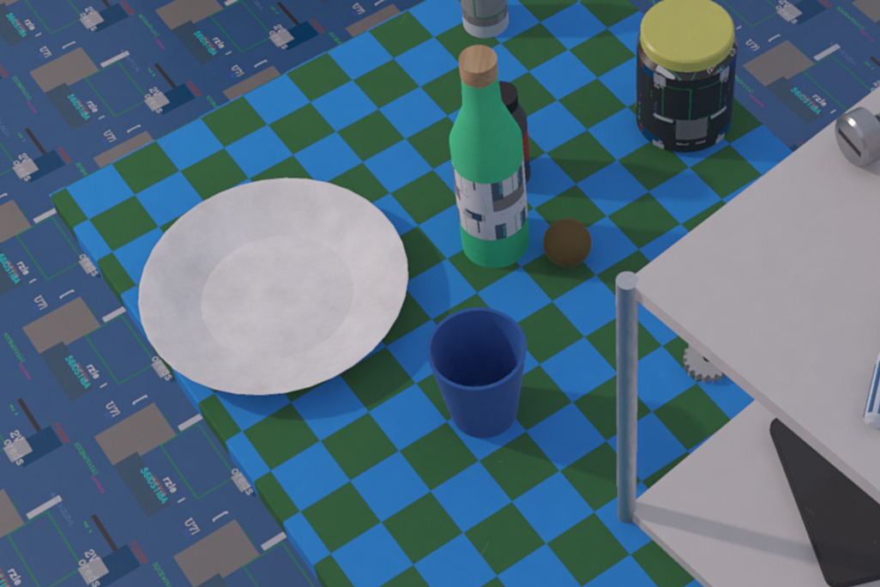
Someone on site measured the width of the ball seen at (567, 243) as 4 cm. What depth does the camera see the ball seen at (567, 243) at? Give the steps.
Physical size ≈ 4.0 cm (from the question)
Edge pixels: (550, 259), (583, 226)
Size in pixels = √((583 − 550)² + (259 − 226)²) = 47 px
Focal length ≈ 1710 px
Depth = focal length × physical size ÷ size in pixels = 1710 × 4.0 ÷ 47 = 145.5 cm
